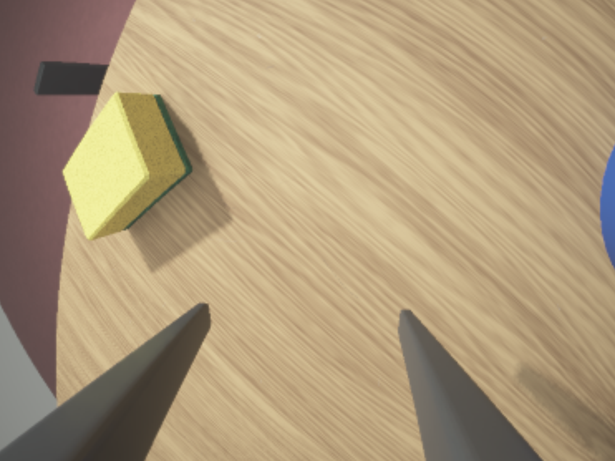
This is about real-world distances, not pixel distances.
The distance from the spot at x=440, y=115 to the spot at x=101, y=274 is 12.5 inches.
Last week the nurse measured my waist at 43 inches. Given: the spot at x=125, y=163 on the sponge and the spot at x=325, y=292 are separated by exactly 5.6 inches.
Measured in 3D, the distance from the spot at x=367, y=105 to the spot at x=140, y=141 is 5.1 inches.
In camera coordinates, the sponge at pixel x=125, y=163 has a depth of 7.7 inches.
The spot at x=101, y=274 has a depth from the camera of 12.1 inches.
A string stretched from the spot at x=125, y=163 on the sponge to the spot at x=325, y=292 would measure 5.6 inches.
